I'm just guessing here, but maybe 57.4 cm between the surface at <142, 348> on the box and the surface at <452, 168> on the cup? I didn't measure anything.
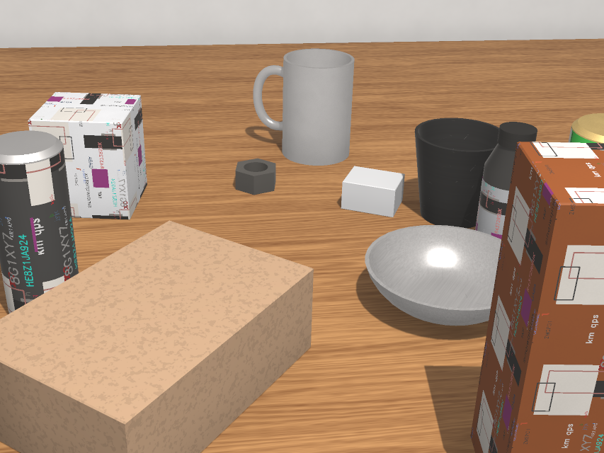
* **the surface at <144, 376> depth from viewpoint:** 43.7 cm
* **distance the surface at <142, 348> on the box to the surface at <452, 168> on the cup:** 35.1 cm
